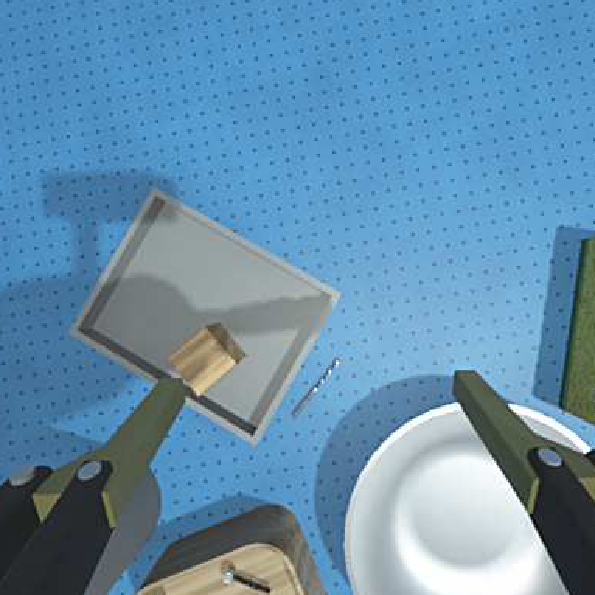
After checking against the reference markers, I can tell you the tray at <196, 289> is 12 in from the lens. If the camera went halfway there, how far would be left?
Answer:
6 in
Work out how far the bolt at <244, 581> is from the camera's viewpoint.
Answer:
approximately 11.6 in
